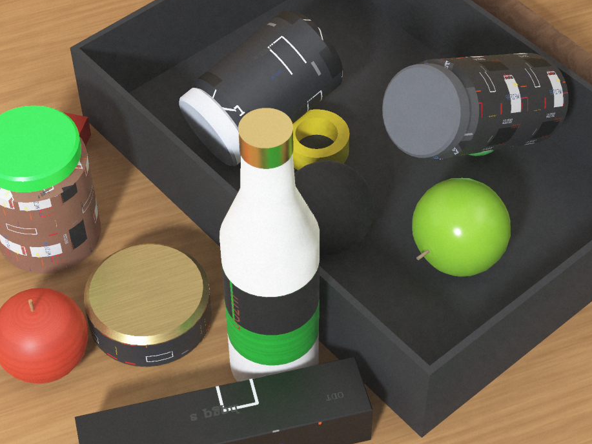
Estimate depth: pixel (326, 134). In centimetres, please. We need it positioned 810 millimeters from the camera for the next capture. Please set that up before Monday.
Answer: About 104.2 cm.
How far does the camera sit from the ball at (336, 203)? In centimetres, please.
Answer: About 92.4 cm.
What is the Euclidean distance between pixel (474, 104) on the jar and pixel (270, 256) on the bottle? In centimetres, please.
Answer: About 17.8 cm.
